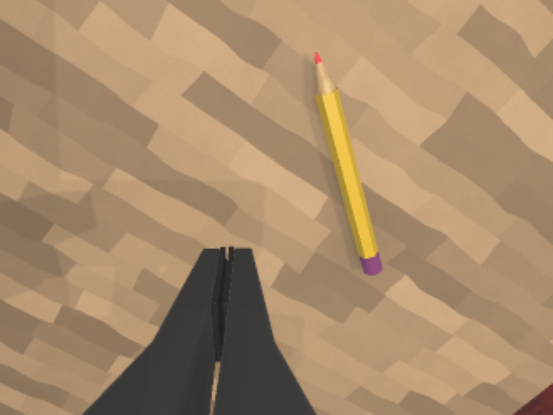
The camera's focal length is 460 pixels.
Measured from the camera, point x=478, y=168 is 20.1 centimeters away.
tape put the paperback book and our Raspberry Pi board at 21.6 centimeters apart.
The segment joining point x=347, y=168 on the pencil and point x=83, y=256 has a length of 12.7 centimeters.
